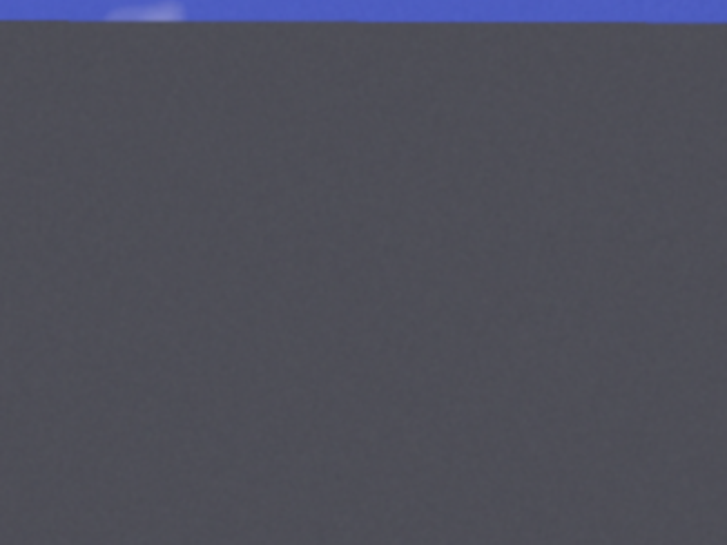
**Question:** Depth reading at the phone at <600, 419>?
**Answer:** 24 cm

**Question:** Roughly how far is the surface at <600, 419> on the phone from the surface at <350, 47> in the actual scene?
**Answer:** 4.2 cm

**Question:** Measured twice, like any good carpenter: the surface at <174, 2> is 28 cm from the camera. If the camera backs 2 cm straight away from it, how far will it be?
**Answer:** 30 cm

